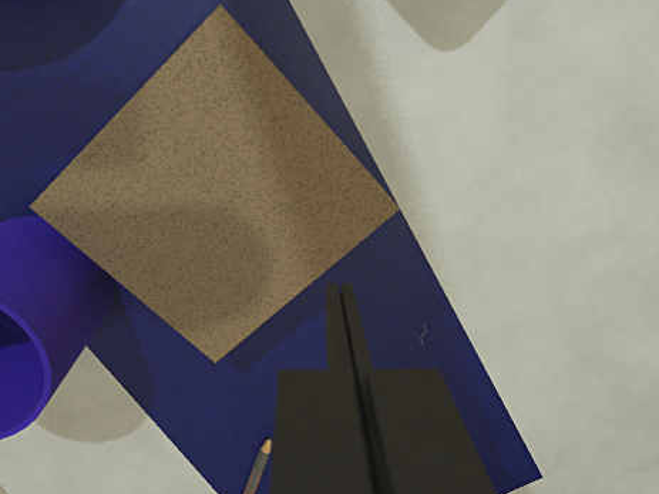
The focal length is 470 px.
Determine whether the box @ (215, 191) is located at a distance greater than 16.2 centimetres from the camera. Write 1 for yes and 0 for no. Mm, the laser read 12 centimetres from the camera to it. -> 0
